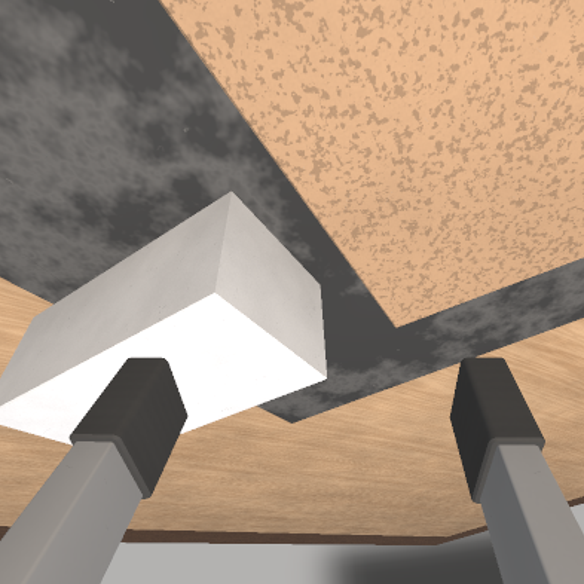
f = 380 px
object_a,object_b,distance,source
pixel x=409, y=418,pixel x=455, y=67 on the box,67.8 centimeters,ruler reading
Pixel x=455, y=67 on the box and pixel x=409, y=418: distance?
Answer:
67.8 centimeters.
